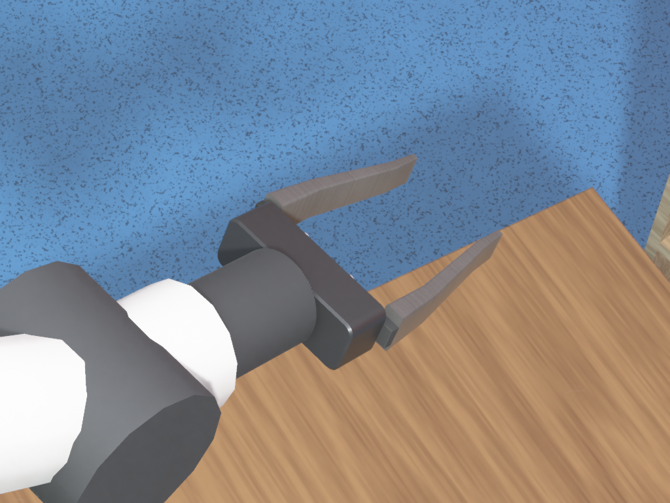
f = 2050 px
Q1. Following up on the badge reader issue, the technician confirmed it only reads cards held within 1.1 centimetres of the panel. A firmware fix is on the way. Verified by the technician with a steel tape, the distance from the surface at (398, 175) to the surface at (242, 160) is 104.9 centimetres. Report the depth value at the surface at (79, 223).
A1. 186 centimetres

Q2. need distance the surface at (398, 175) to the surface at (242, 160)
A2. 104.9 centimetres

